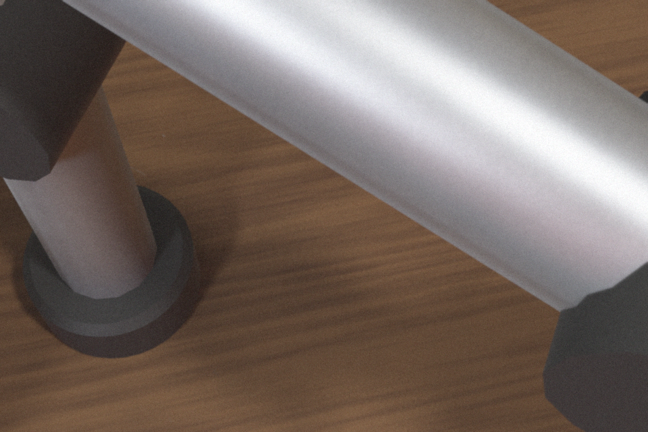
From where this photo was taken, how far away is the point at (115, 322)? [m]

0.421

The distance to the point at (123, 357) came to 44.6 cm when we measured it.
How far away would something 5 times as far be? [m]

2.23

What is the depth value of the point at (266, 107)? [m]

0.186

